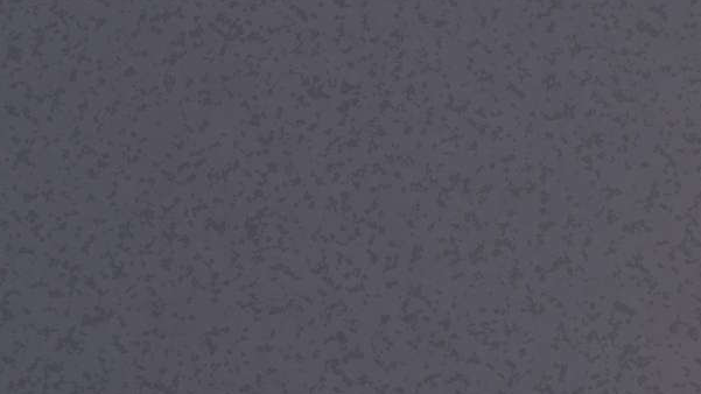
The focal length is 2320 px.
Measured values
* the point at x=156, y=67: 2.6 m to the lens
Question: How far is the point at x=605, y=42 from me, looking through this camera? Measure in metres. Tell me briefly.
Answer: The camera is 2.6 m from the point at x=605, y=42.

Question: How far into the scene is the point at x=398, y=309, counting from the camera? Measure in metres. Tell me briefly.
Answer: That's 2.5 m.

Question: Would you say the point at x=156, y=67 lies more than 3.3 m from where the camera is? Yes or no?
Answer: No

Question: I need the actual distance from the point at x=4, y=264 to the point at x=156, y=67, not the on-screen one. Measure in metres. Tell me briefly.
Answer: Straight line: 0.3 m.

